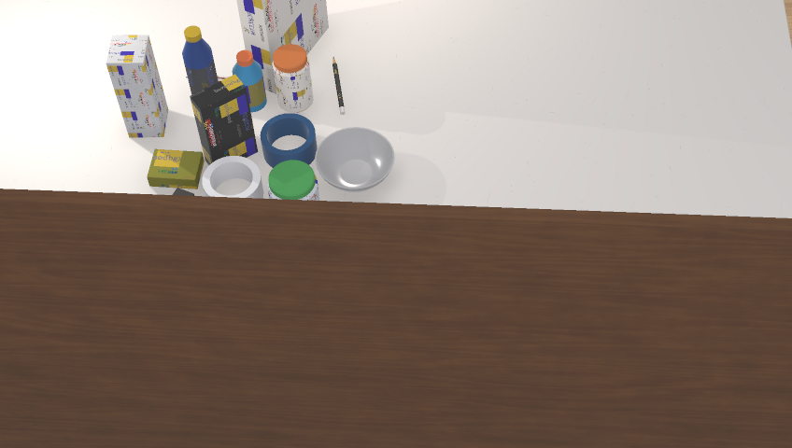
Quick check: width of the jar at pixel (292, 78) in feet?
0.2
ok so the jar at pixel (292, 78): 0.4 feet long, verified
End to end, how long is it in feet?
0.4
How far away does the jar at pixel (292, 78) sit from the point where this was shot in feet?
6.7
